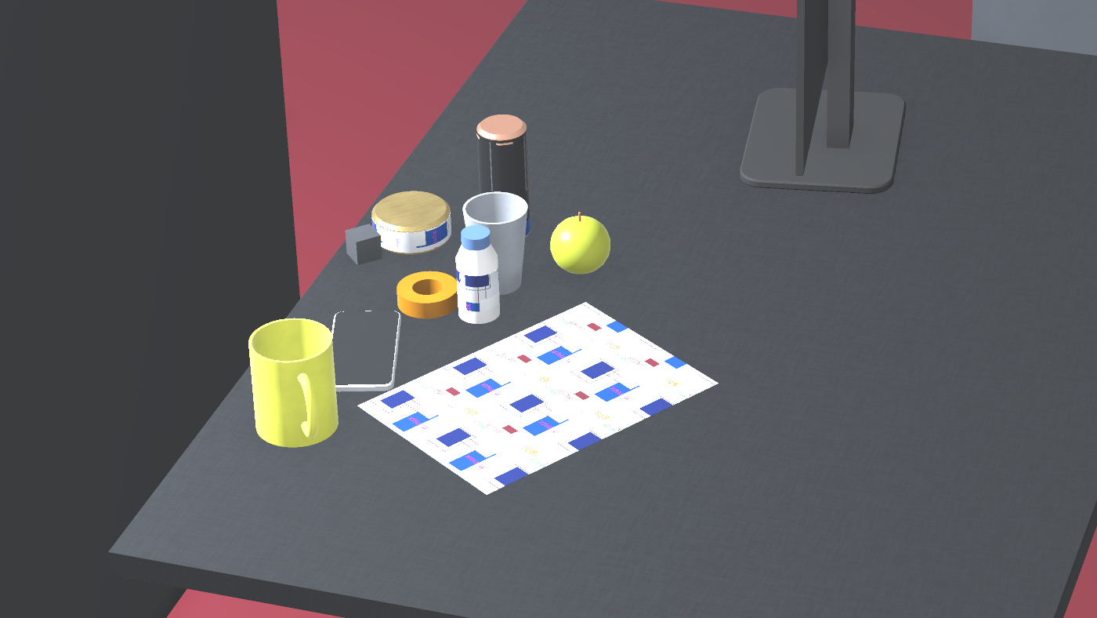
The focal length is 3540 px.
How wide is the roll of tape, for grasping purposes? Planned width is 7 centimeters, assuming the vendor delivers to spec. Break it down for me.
Distance ≈ 368.8 cm
Edges: (397, 296), (457, 293)
Size in the image = √((457 − 397)² + (296 − 293)²) = 60 px
True size = distance × size in the image ÷ focal length = 368.8 × 60 ÷ 3540 = 6.3 cm
